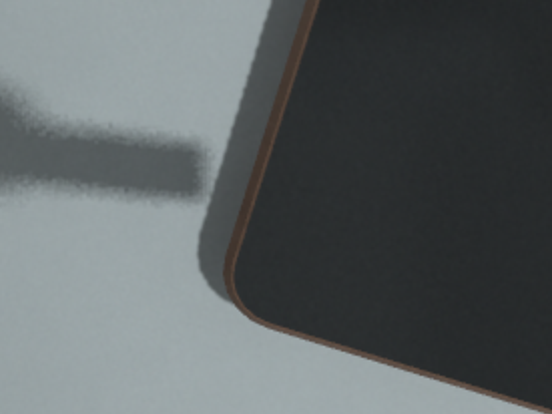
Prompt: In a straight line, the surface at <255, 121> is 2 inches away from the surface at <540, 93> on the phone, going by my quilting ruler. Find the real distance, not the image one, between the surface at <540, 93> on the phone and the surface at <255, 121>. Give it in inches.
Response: 2

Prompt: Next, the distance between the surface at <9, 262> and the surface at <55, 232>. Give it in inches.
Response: 0.4

